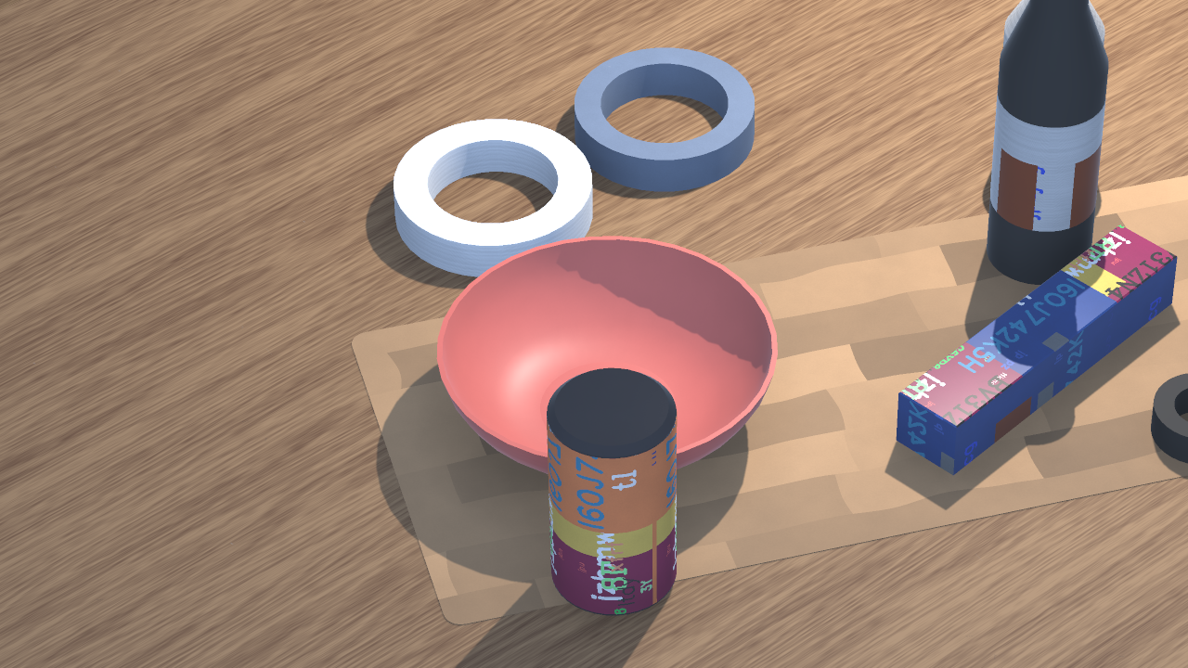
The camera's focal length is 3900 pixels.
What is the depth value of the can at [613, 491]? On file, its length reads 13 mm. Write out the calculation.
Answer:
13 mm can't be right, so I'll go by the picture.
Physical span ≈ 13.2 cm
Opposite edges: (611, 368), (611, 614)
Apparent span = 614 - 368 = 246 px
Distance from the camera = focal length × physical span / apparent span = 3900 × 13.2 / 246 = 209.3 cm
